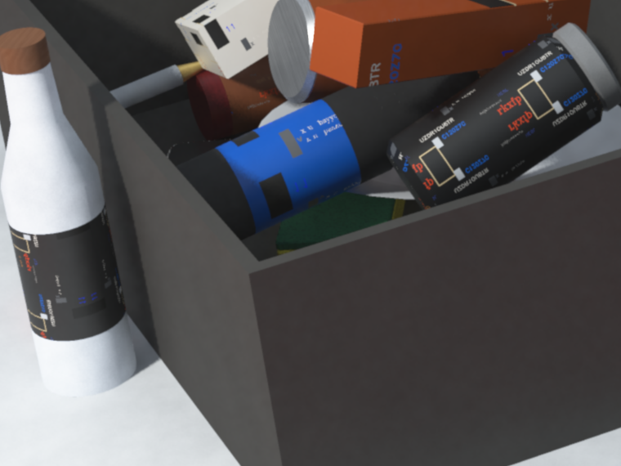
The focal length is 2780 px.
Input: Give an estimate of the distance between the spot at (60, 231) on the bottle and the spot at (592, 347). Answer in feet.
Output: About 1.1 feet
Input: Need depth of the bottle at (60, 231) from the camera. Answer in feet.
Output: About 5.5 feet
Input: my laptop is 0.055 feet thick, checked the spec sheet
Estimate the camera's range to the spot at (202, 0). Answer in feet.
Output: About 6.8 feet
